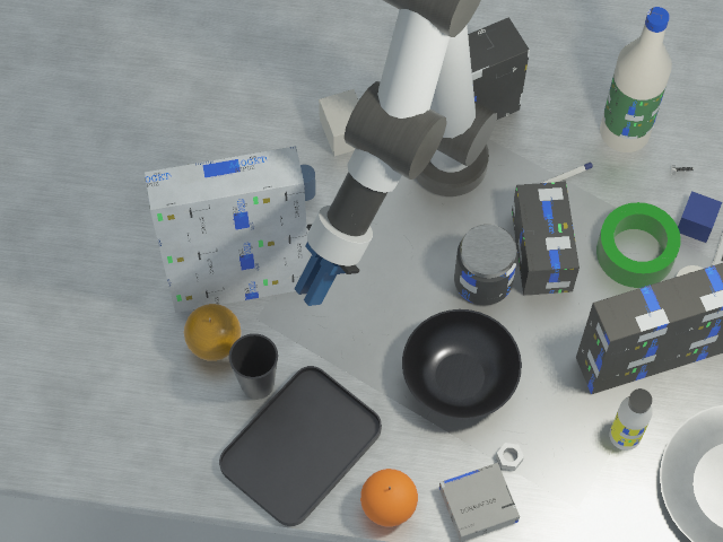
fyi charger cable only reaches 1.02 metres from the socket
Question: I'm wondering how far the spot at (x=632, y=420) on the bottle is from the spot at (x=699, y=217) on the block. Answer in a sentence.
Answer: It comes to 0.36 metres.

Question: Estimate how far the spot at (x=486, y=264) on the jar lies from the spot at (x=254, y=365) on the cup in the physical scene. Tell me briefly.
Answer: Around 0.35 metres.

